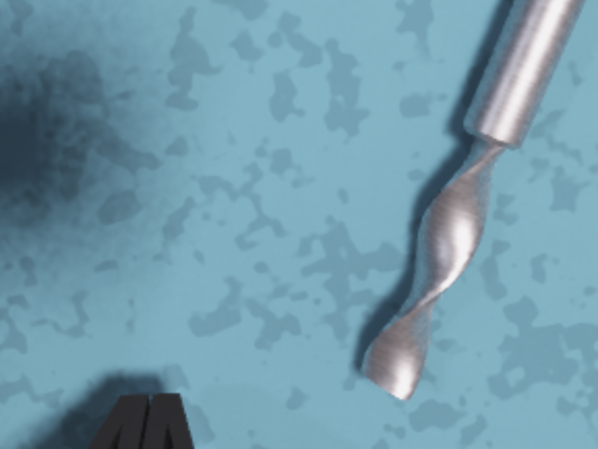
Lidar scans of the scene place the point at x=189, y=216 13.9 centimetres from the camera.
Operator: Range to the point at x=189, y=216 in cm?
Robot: 13.9 centimetres
